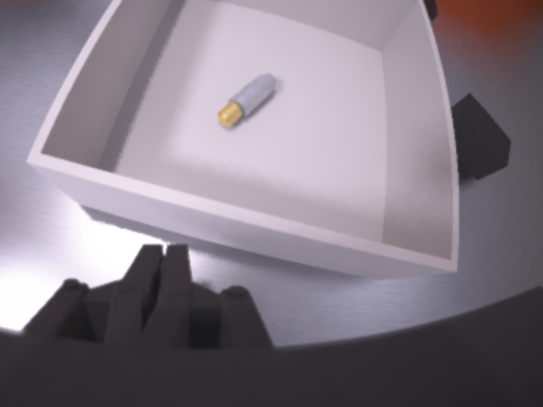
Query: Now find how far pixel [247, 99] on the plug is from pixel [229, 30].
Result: 8 cm
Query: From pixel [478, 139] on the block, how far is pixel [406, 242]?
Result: 12.7 cm
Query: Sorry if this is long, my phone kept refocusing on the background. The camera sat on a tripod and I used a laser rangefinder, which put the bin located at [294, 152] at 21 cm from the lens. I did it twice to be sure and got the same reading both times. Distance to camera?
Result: 21 cm
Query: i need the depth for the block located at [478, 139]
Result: 22.6 cm
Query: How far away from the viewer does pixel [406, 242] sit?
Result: 18.3 cm
